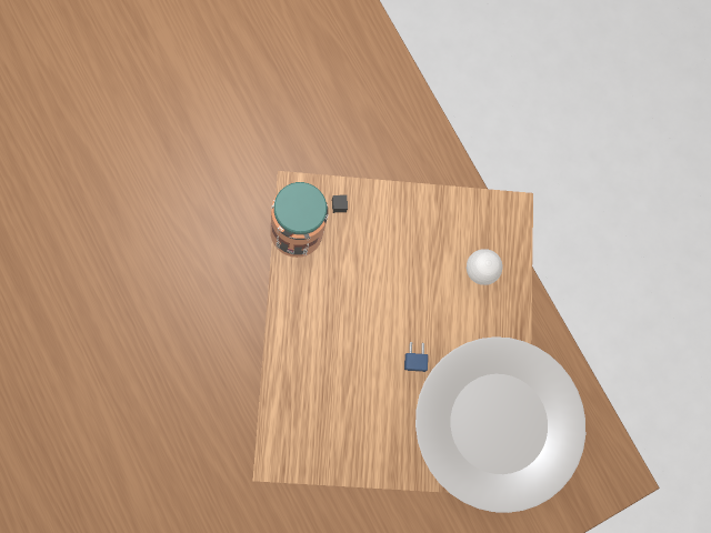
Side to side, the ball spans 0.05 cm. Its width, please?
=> 0.05 cm can't be right. It looks like about 0.05 m.
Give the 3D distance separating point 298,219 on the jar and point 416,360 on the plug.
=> Around 0.29 m, point to point.
